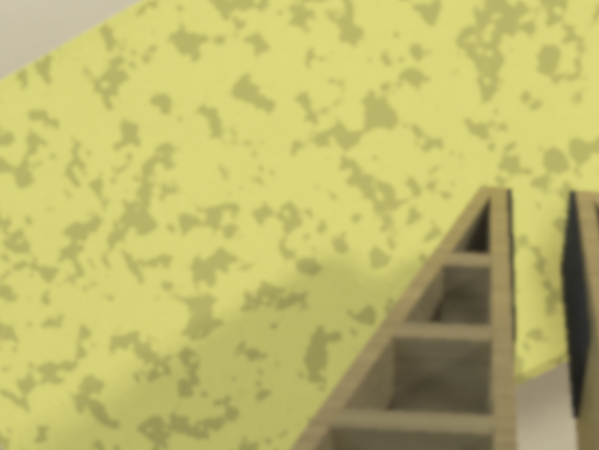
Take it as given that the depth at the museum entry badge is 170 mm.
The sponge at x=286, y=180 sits 141 mm from the camera.
